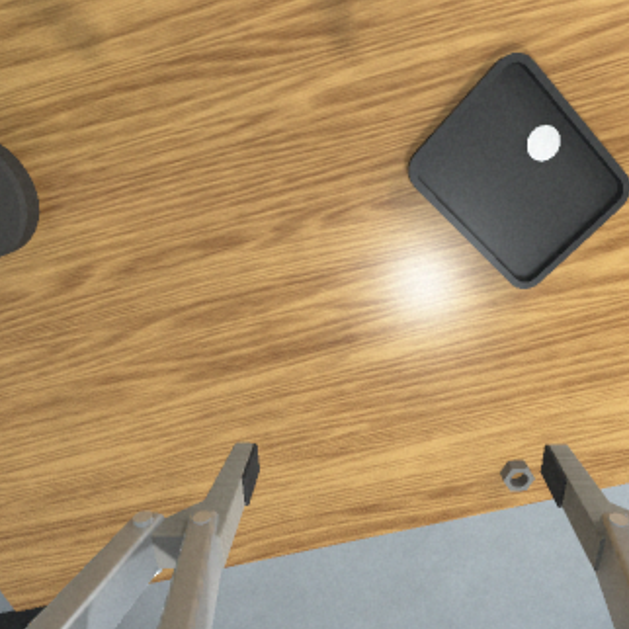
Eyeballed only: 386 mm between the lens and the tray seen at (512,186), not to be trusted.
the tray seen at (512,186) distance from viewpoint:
391 mm
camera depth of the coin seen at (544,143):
378 mm
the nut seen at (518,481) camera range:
473 mm
